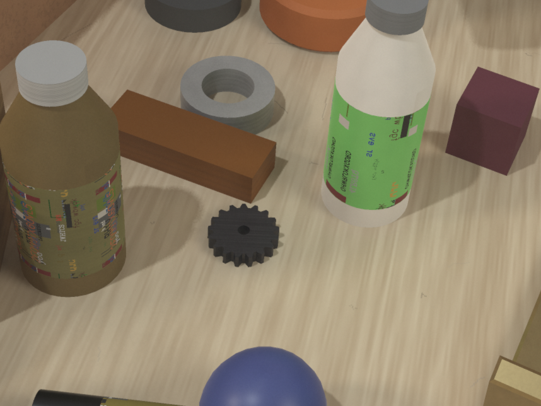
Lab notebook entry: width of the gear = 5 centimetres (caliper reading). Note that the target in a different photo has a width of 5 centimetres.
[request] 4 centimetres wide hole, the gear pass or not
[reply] no
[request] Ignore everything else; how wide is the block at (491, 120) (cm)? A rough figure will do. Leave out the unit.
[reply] 6
